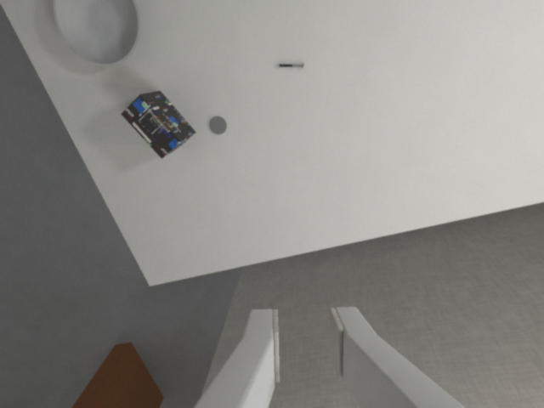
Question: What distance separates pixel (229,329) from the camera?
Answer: 814 millimetres

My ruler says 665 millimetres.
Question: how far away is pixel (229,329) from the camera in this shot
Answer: 665 millimetres

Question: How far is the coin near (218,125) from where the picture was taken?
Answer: 362 millimetres

